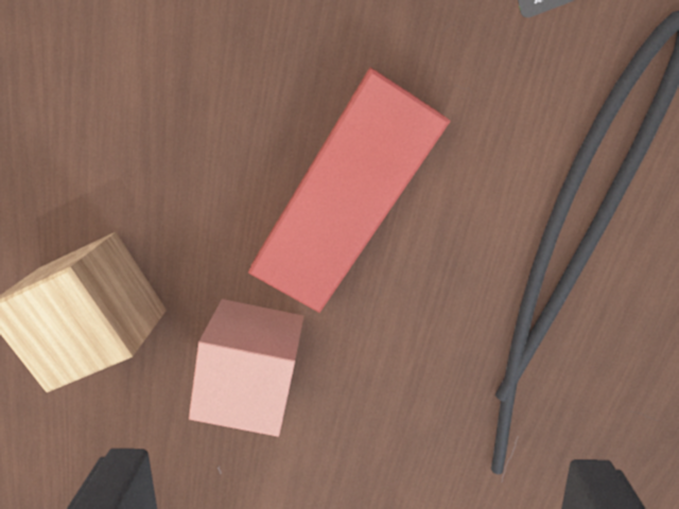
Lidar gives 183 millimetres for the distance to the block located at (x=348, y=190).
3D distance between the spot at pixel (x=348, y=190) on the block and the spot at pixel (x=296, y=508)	168 millimetres
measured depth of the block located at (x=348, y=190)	183 millimetres
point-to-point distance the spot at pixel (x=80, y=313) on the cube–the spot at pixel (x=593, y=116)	192 millimetres
